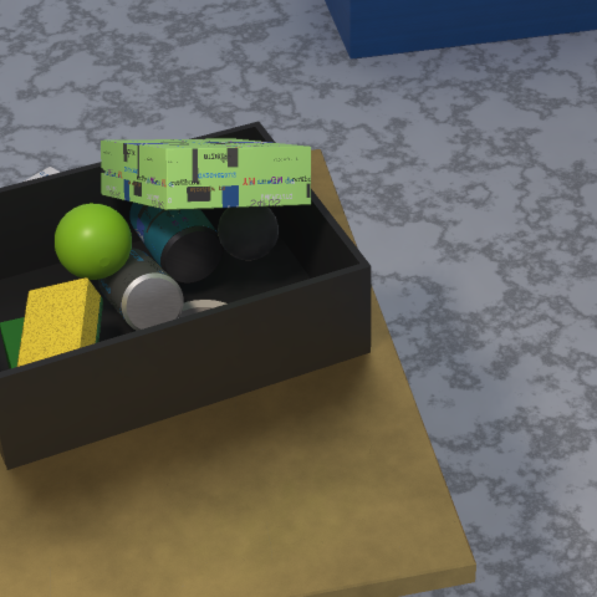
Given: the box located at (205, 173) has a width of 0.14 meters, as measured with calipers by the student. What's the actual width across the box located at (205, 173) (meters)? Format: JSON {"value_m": 0.14}
